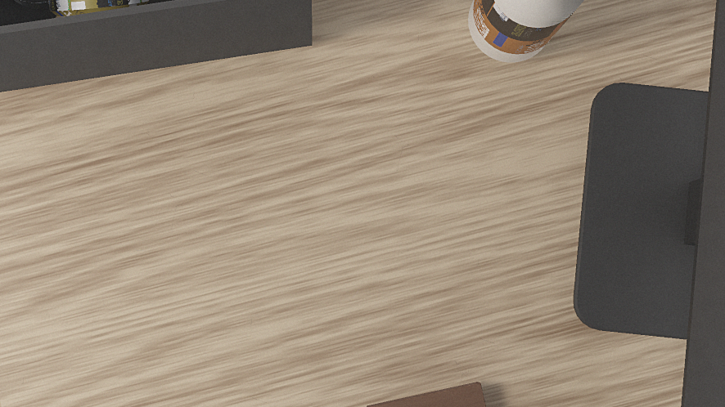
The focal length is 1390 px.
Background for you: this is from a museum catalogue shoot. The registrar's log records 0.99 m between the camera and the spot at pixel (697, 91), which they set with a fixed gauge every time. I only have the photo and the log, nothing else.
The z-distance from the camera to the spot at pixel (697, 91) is 0.99 m.
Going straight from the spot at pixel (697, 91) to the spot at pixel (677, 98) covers 0.015 m.
